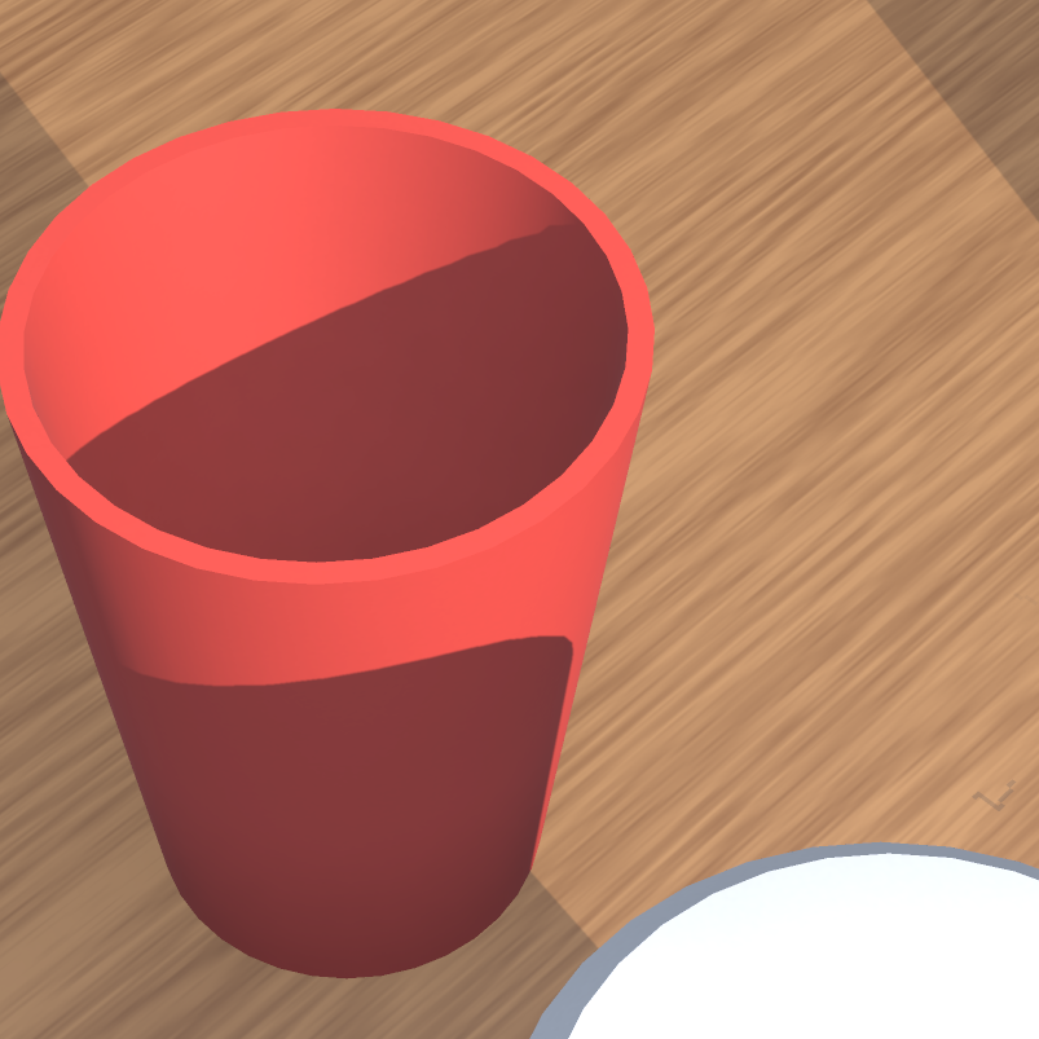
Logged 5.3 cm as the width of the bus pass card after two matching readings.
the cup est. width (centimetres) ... 7
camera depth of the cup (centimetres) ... 40.2
